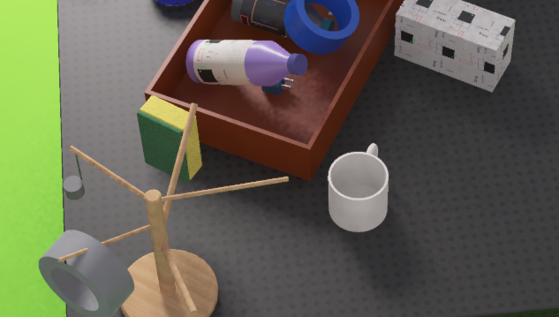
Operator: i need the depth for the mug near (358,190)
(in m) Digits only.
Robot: 2.33
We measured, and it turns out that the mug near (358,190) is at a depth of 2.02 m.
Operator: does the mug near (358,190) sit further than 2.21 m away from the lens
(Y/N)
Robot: N
